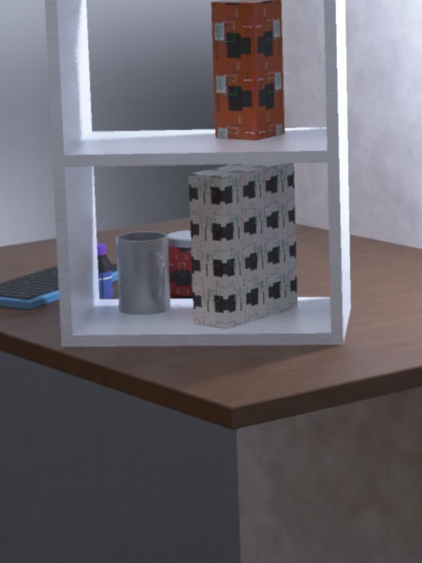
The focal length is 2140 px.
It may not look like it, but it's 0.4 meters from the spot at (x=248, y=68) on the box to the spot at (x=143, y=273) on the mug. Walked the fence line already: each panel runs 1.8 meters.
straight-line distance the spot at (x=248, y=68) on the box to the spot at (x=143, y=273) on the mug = 0.4 meters
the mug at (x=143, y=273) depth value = 3.7 meters
